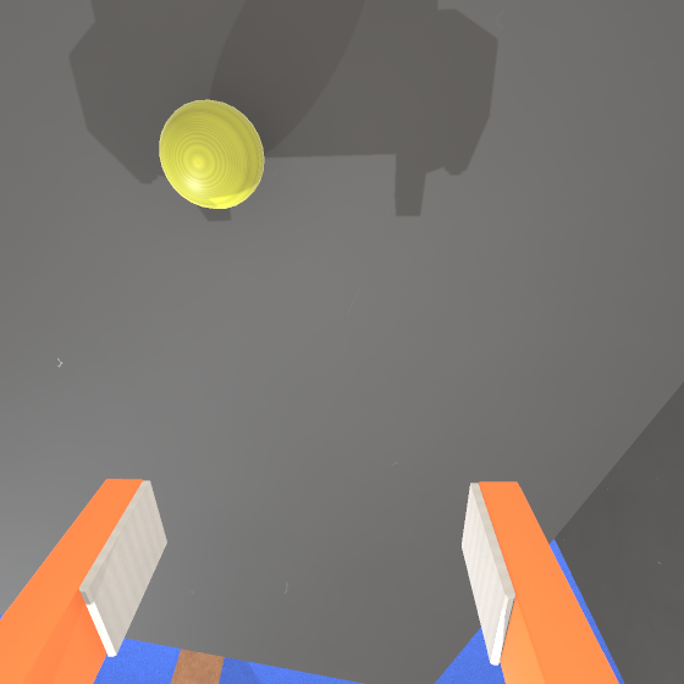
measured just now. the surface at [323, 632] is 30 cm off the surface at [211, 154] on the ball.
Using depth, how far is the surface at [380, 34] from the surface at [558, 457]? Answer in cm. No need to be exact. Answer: Approx. 20 cm
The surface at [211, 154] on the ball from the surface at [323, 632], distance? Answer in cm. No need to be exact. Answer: 30 cm
